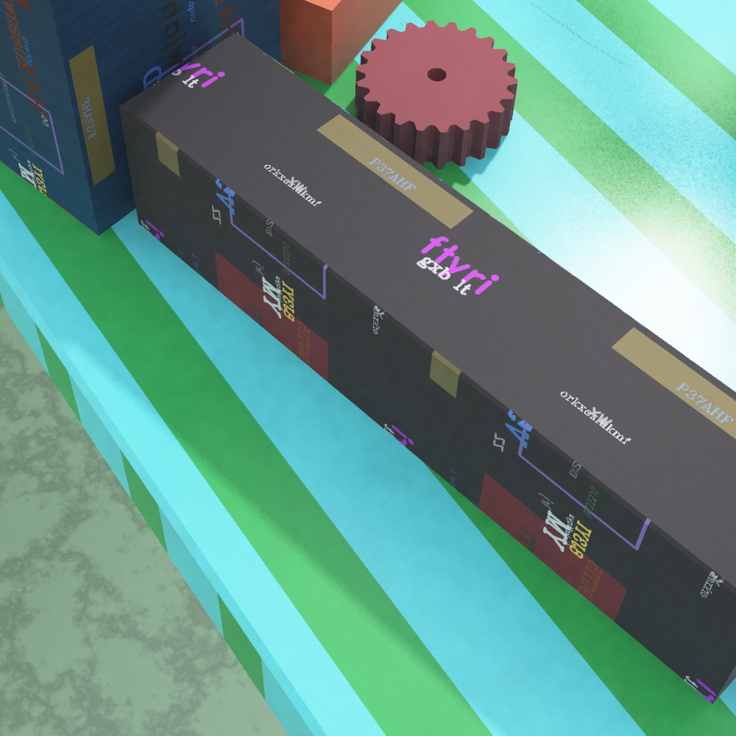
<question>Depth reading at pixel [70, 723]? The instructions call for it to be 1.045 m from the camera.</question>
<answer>It's 1.237 m away.</answer>
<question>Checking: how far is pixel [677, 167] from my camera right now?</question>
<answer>0.407 m from the camera.</answer>
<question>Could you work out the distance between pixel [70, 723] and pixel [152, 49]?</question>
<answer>That's roughly 0.99 m.</answer>
